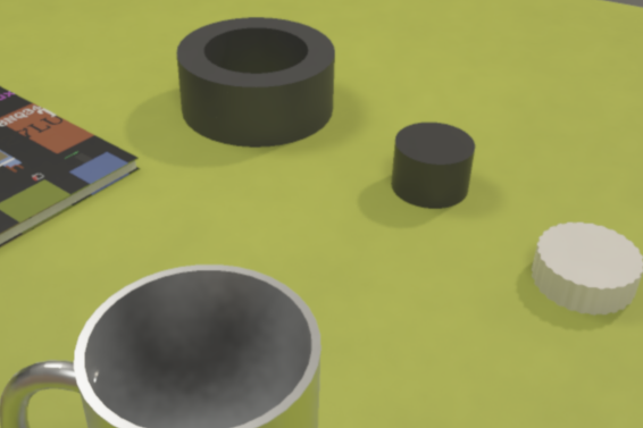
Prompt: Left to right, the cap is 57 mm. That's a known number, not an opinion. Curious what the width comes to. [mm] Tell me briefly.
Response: 57 mm

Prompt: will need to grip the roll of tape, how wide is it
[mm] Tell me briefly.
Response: 111 mm

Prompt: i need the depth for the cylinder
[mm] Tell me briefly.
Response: 516 mm from the camera.

